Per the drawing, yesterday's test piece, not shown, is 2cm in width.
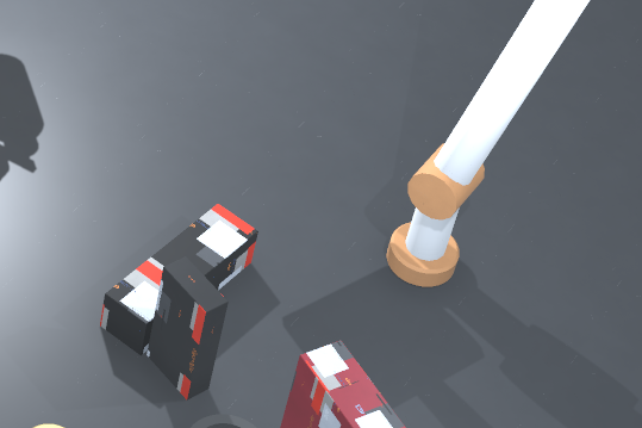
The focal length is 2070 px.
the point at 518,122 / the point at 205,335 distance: 78cm
